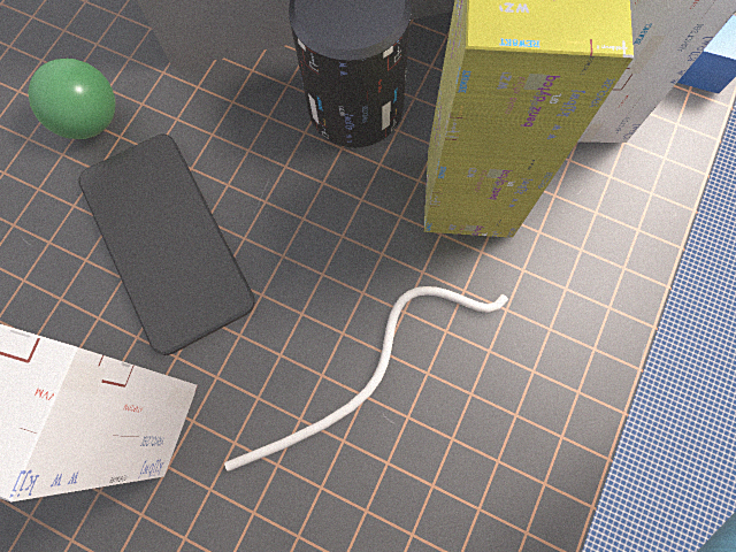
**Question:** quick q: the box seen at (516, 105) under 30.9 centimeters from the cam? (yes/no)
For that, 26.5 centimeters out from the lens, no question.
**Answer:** Yes

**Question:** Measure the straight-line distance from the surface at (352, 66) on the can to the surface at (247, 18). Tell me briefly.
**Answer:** 14.5 centimeters

